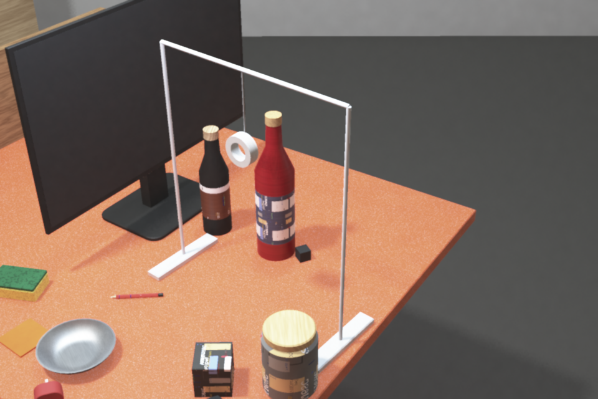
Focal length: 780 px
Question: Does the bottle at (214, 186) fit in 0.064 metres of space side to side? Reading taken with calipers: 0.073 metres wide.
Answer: no

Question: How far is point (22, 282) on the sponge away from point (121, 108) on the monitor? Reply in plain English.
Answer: It comes to 0.471 metres.

